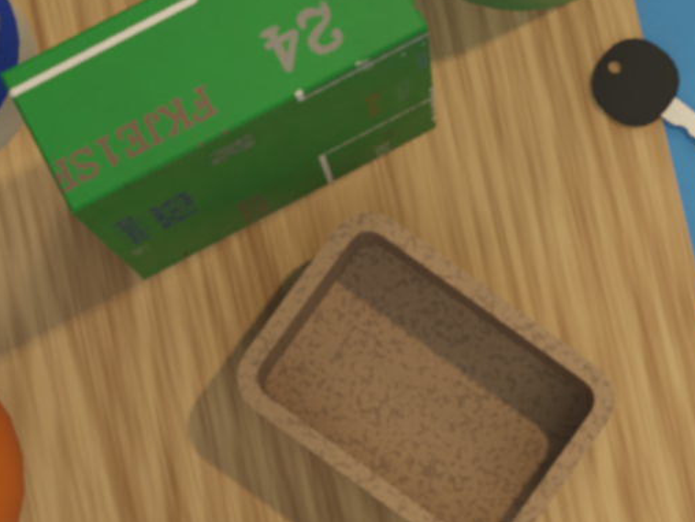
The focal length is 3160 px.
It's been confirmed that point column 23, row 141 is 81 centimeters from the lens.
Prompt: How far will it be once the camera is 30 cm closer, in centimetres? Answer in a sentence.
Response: That would be 51 cm.

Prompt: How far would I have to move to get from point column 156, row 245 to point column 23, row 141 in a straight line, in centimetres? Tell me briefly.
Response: Straight line: 6.8 cm.

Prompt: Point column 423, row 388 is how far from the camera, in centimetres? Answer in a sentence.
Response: That's 79.7 cm.

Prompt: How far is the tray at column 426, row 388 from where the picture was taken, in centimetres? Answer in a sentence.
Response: That's 79.7 cm.

